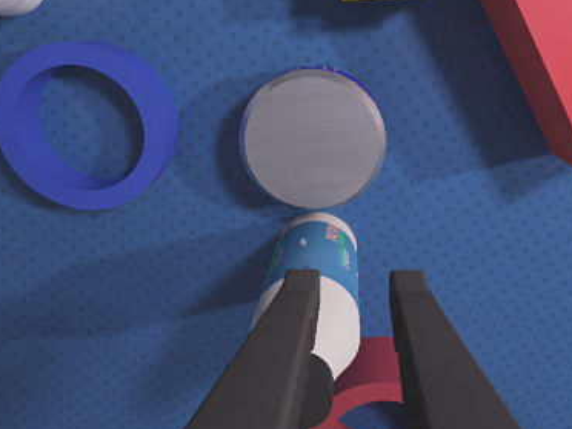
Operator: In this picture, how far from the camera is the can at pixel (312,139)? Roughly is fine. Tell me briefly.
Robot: Somewhere near 28 cm.
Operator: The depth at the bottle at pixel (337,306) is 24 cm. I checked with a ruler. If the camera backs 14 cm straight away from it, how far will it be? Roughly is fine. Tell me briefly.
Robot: That comes to 38 cm.
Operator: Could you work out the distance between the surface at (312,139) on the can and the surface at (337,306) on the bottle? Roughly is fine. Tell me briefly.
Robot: 10 cm
